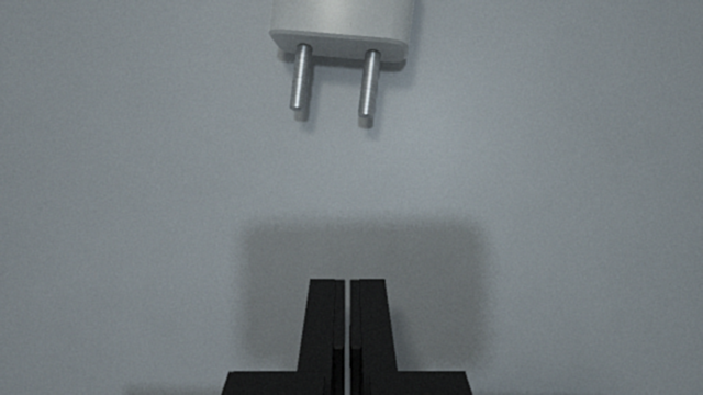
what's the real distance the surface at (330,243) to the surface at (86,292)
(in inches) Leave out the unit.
3.1
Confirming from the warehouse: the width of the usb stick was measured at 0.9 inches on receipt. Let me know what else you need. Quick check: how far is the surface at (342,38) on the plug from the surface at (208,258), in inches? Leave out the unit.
2.9
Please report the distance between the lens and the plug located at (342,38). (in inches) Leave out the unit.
4.3
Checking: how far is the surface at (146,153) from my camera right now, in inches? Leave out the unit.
5.1
